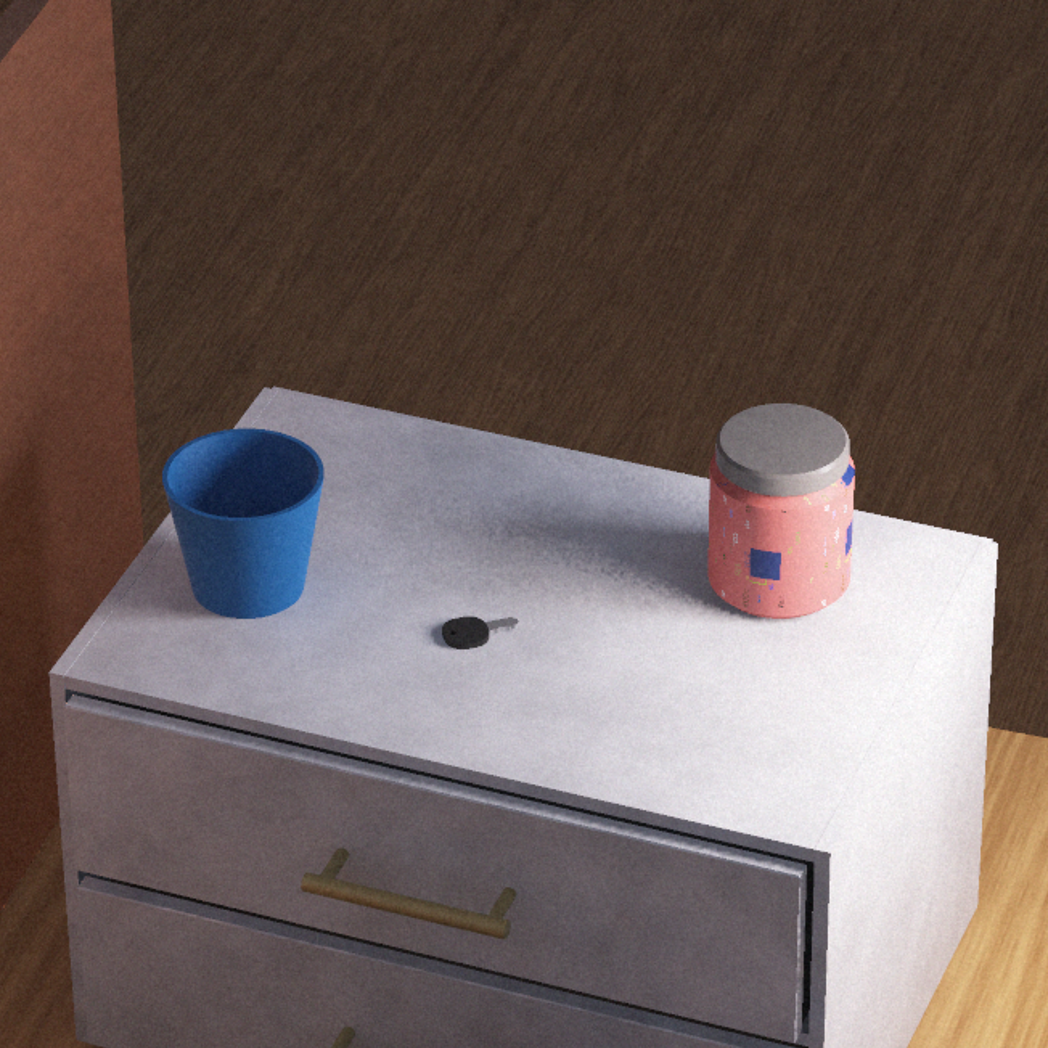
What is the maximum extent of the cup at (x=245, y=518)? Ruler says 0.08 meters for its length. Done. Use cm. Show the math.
Actual span ≈ 8.0 cm, as given
There's nothing to calculate: the length is 8.0 cm.
